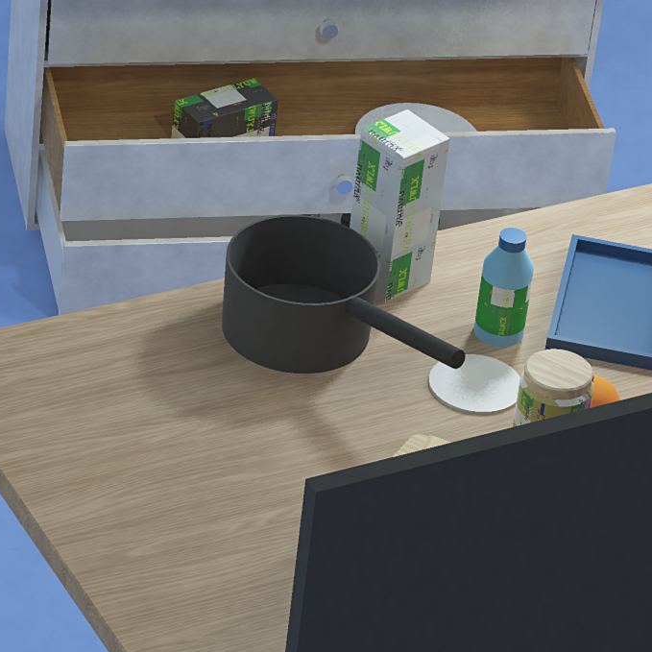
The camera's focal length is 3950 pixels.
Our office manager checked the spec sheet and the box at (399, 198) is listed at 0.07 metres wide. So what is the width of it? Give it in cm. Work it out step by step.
Physical size = 7.0 cm (given)
There's nothing to calculate: the width is 7.0 cm.
